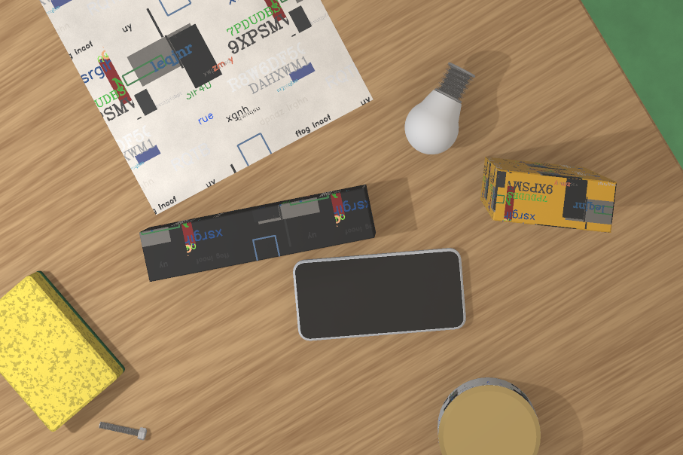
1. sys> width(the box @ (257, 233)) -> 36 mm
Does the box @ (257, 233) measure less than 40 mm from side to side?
yes
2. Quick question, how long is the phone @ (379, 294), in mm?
116 mm
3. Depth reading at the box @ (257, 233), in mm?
796 mm
